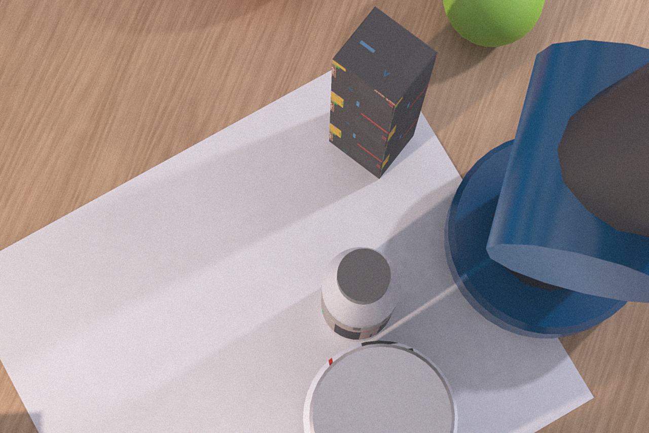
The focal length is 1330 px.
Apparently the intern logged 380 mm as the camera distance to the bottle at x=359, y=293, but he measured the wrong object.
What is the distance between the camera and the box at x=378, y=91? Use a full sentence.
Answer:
The camera sees the box at x=378, y=91 at a depth of 716 mm.
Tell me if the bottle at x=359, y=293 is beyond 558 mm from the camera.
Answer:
yes
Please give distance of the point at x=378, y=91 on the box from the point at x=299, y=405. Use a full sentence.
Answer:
A straight line from the point at x=378, y=91 on the box to the point at x=299, y=405 would be 246 mm long.
